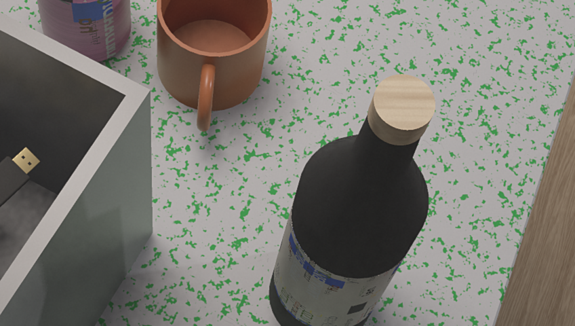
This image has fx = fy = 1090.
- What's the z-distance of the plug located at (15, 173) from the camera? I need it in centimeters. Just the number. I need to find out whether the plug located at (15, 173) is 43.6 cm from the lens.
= 64.5
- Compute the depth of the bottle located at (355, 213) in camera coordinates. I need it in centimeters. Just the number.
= 58.9
